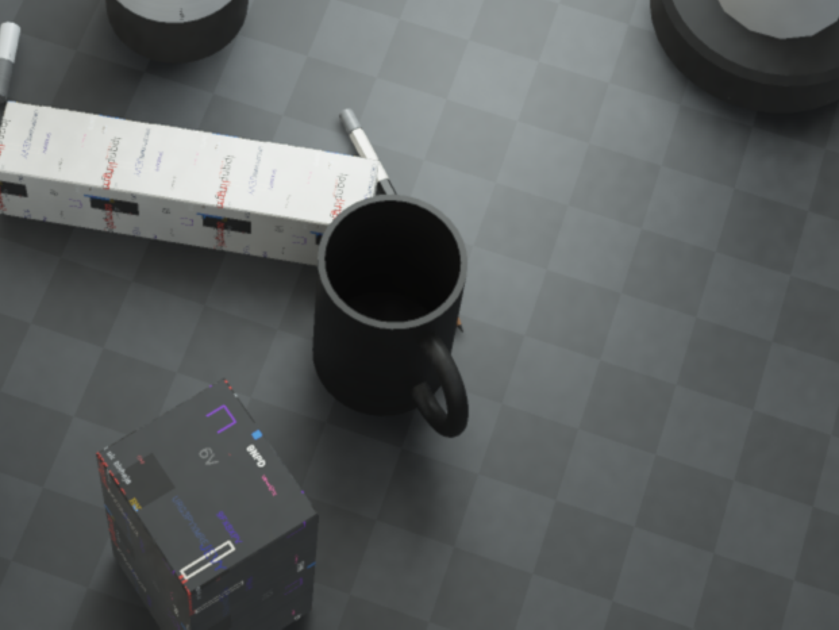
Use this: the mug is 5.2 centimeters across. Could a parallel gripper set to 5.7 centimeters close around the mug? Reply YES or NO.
YES

